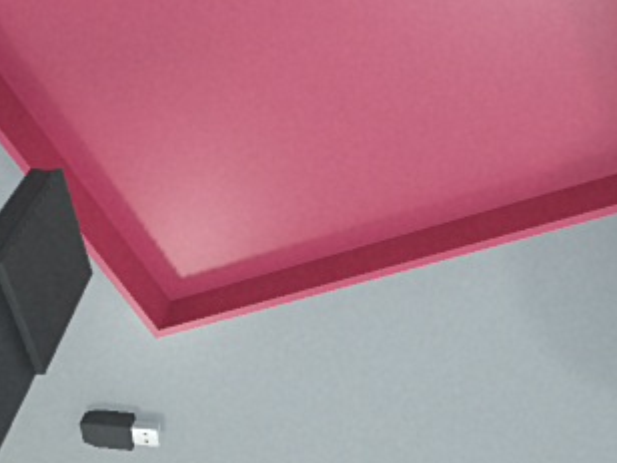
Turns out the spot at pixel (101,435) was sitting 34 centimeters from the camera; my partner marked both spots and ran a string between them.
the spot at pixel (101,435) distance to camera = 34 centimeters
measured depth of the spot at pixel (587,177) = 23 centimeters
